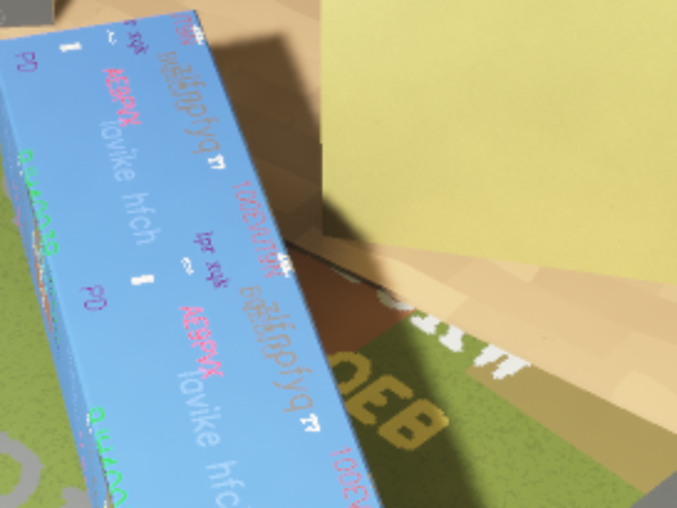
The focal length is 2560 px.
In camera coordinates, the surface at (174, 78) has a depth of 51.5 centimetres.
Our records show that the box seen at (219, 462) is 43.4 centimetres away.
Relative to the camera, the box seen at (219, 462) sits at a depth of 43.4 centimetres.
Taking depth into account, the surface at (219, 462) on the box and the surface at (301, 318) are 3.8 centimetres apart.
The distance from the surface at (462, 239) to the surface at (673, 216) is 4.4 centimetres.
